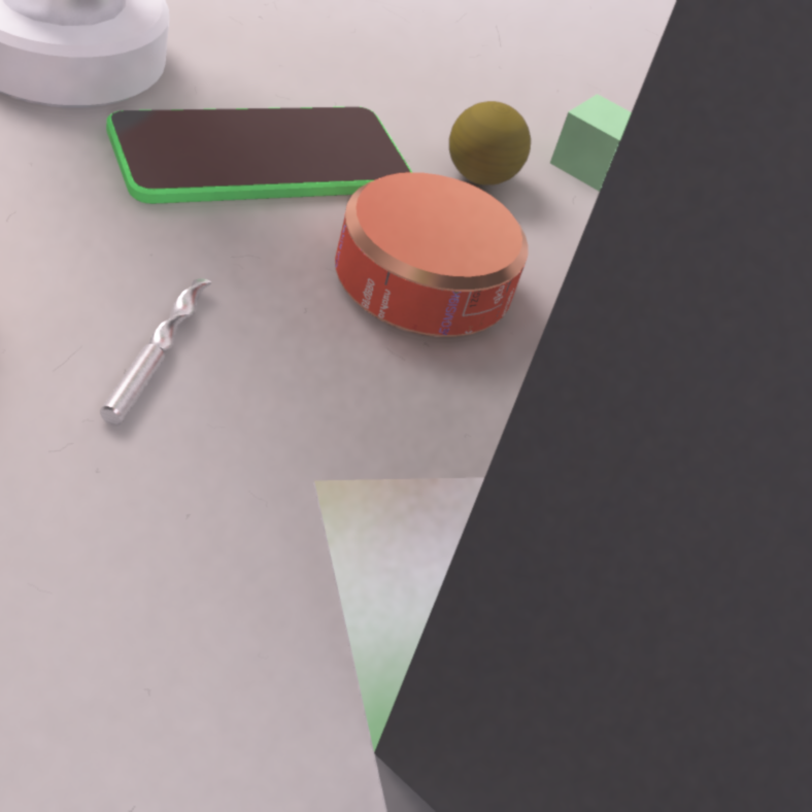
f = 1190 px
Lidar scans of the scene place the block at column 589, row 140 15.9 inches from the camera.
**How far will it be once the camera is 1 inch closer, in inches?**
14.9 inches.

